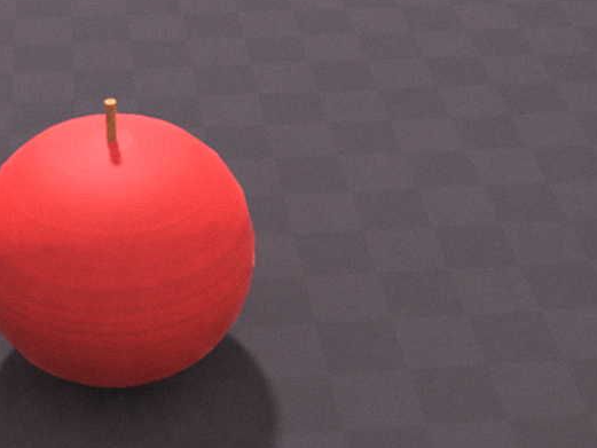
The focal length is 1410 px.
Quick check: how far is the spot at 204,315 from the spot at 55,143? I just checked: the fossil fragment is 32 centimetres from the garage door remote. 5.3 centimetres
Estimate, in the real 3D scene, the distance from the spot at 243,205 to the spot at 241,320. 4.7 centimetres
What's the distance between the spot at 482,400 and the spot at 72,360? 10.2 centimetres
